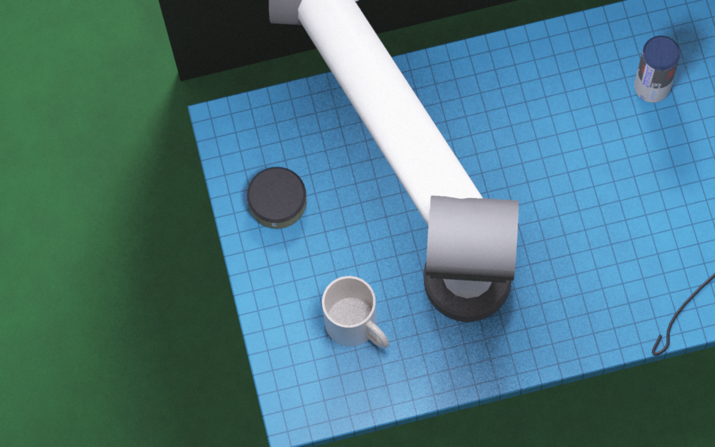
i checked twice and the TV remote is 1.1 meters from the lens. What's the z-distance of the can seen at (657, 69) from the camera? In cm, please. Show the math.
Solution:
Physical span ~ 5.1 cm
Endpoints: (639, 64), (674, 73)
Apparent span = sqrt((674 - 639)**2 + (73 - 64)**2) = 36 px
Focal length ~ 2220 px
Depth = focal length * physical span / apparent span = 2220 * 5.1 / 36 = 314.5 cm
